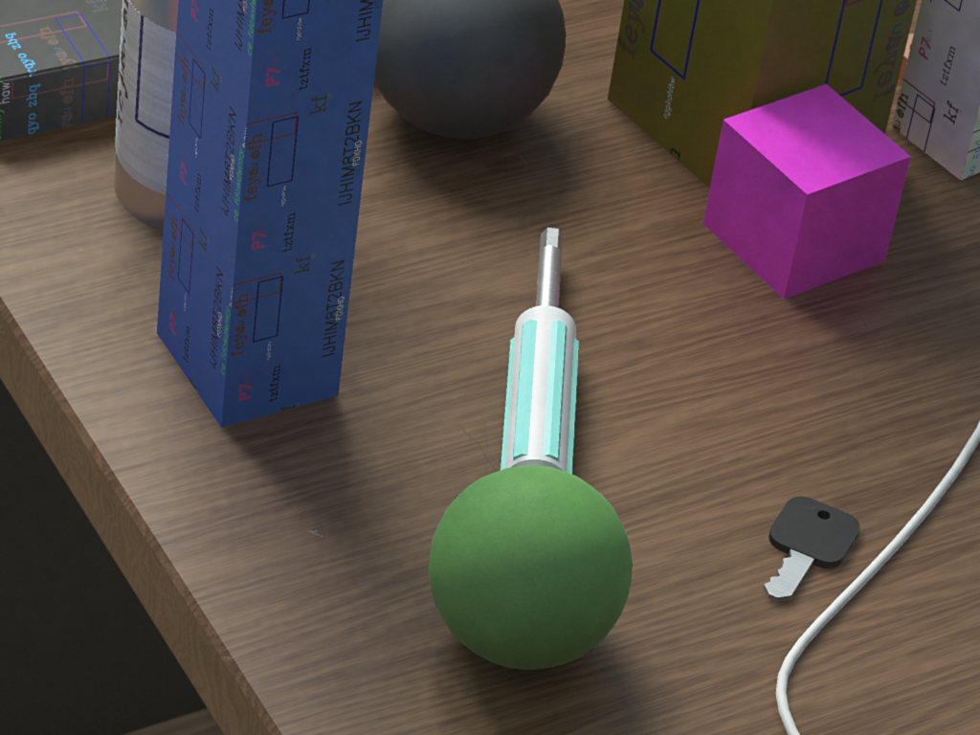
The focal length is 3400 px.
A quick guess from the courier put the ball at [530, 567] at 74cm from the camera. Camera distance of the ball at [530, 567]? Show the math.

True size ≈ 5.6 cm
Endpoints: (440, 522), (621, 612)
Apparent size = sqrt((621 - 440)^2 + (612 - 522)^2) = 202 px
Depth = focal length * true size / apparent size = 3400 * 5.6 / 202 = 94.3 cm
